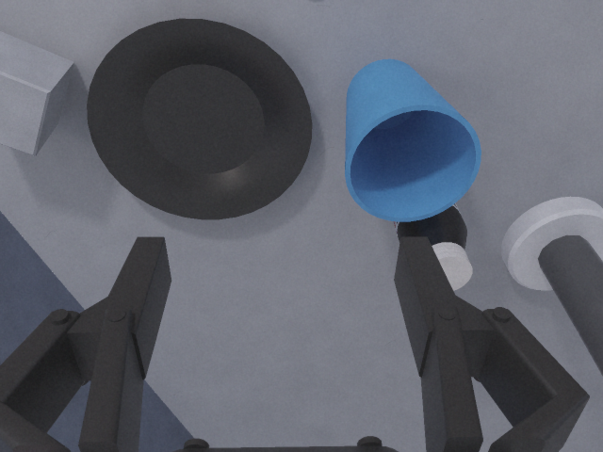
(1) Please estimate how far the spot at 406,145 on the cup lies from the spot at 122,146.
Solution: 19.6 centimetres
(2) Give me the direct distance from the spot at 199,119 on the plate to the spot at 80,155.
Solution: 9.5 centimetres
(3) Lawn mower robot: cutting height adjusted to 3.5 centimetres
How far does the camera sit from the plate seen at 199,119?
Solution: 36.5 centimetres
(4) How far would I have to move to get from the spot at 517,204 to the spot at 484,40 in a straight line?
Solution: 14.6 centimetres
